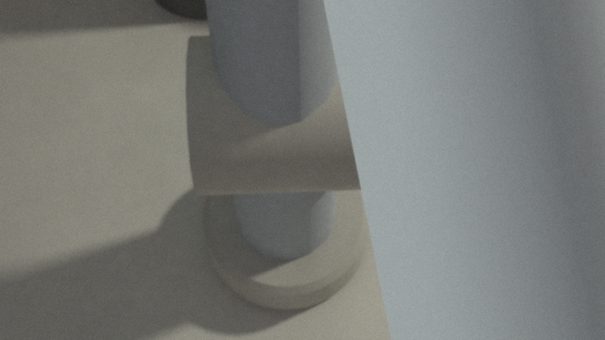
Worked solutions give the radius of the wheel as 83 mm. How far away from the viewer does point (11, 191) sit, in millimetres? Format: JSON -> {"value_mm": 616}
